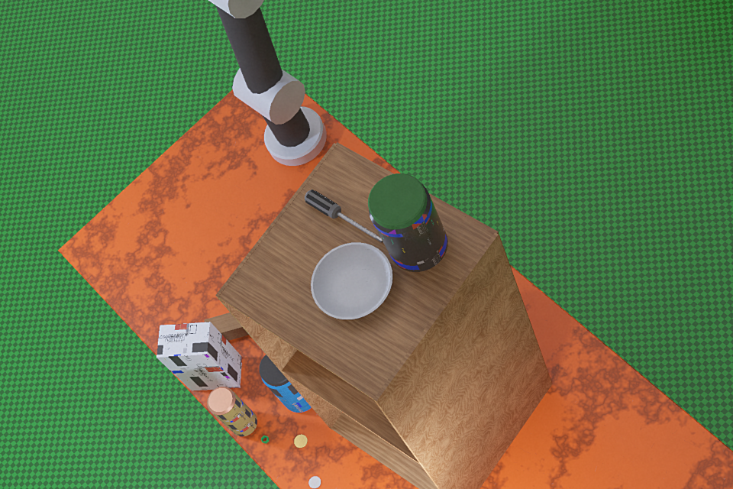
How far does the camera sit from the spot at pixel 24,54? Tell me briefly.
4.05 m from the camera.
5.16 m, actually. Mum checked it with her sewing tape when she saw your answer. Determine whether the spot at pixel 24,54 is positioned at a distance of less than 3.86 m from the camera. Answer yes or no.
no
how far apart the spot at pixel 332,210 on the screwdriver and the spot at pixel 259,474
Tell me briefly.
I get 1.94 m.
